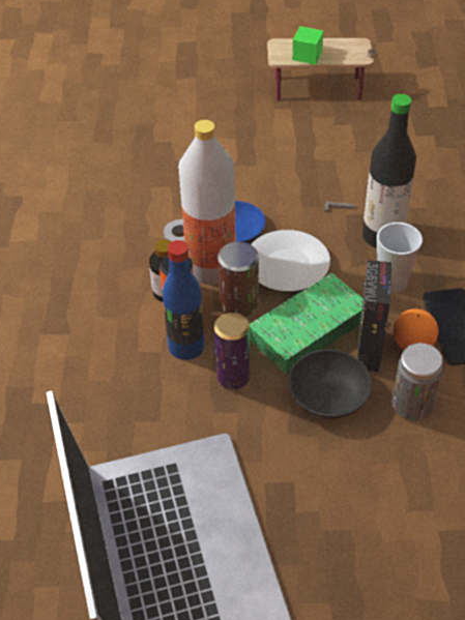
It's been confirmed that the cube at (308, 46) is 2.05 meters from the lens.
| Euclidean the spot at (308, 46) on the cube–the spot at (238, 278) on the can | 0.65 meters |
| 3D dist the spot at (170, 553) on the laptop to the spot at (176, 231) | 0.68 meters |
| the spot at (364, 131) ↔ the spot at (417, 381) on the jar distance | 0.76 meters |
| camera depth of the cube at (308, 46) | 2.05 meters |
